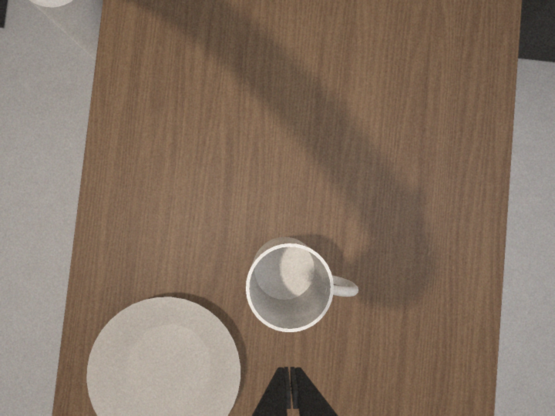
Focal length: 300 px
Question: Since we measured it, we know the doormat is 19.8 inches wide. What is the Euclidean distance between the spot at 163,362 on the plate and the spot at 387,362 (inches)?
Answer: about 11.3 inches

